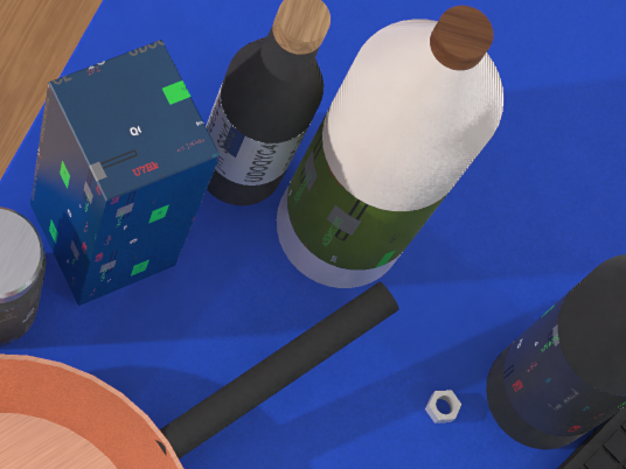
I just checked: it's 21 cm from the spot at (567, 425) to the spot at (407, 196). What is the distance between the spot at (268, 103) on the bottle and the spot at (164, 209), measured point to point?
around 9.4 cm

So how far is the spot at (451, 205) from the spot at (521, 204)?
around 5.3 cm

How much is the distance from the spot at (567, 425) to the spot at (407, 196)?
21 cm

